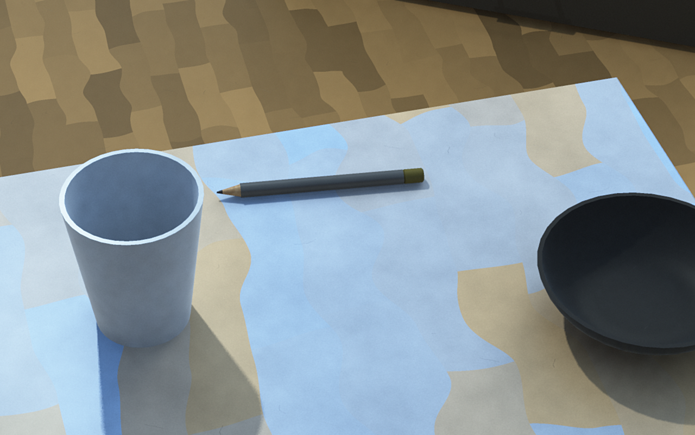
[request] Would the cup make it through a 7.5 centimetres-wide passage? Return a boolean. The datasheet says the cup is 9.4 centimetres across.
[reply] False
